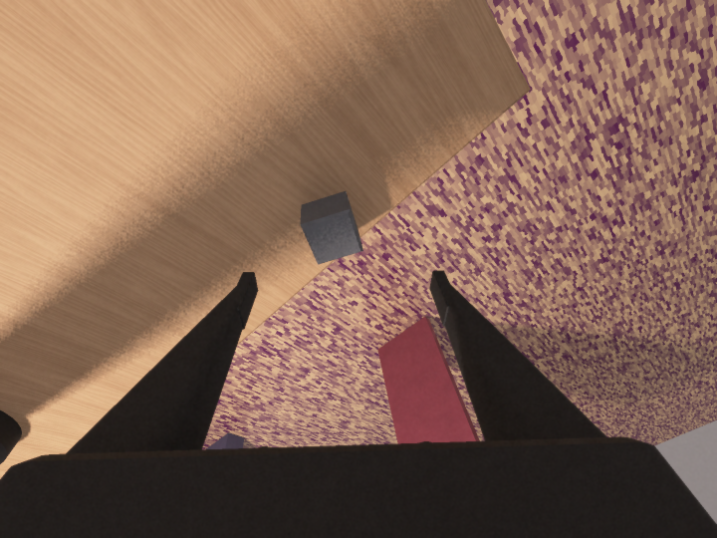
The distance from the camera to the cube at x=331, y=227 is 172 mm.
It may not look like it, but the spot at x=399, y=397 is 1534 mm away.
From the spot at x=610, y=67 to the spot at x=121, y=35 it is 1495 mm.
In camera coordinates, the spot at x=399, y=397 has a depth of 1534 mm.
